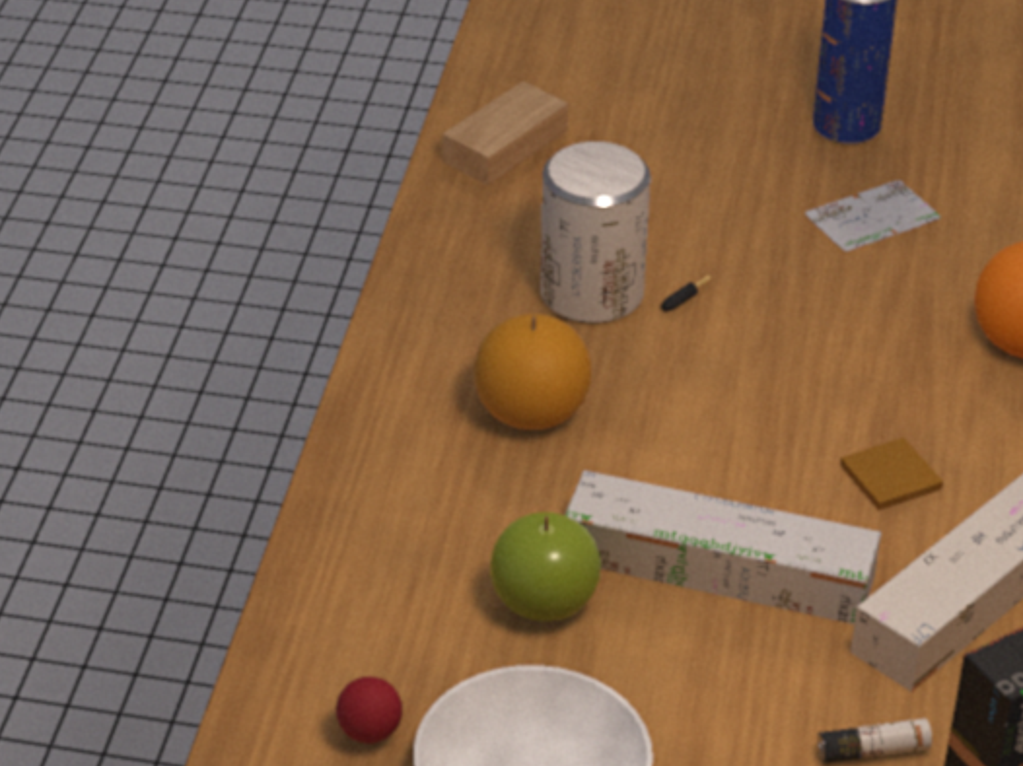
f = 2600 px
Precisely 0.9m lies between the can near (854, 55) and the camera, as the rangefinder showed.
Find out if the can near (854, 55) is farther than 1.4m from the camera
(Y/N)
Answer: N
